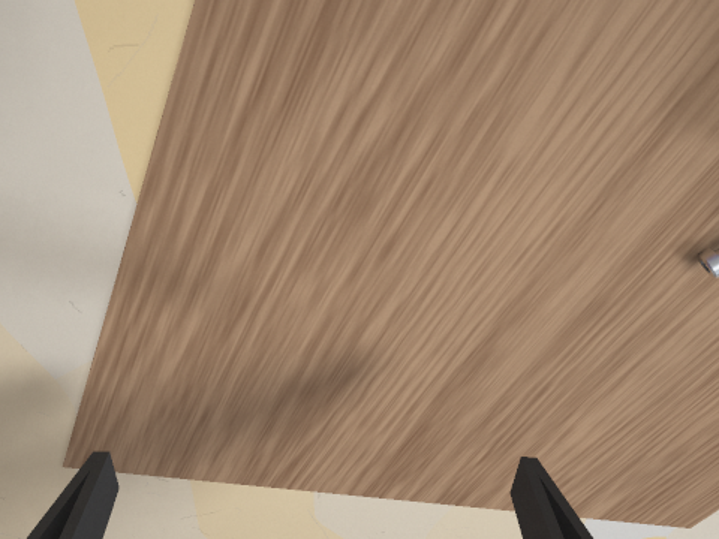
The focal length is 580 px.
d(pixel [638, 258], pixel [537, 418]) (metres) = 0.084
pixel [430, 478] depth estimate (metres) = 0.258
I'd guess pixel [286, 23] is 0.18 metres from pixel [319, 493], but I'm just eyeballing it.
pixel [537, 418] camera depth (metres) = 0.241
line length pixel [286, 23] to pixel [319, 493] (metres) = 0.197
